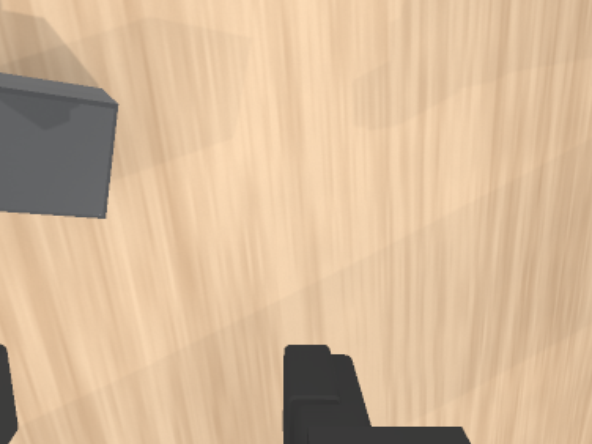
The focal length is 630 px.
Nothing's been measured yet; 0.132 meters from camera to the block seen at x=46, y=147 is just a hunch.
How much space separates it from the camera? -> 0.162 meters
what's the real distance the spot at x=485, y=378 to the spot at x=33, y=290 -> 0.219 meters
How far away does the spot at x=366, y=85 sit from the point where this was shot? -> 0.232 meters
